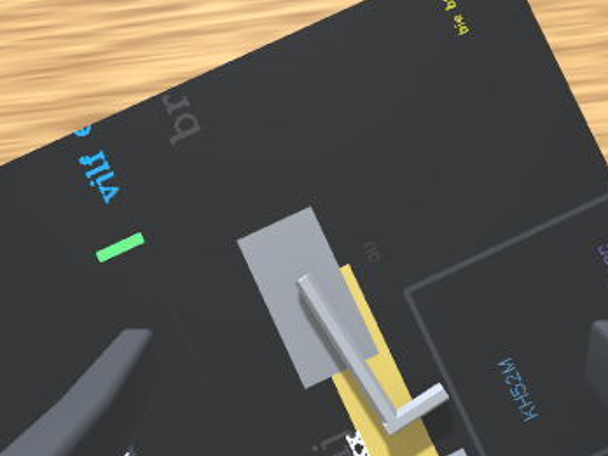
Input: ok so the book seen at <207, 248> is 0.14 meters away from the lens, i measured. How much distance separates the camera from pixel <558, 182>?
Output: about 0.139 meters
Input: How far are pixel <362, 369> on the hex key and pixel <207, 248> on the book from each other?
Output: about 0.05 meters
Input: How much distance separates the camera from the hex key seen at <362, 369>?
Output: about 0.133 meters
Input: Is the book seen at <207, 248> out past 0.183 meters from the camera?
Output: no
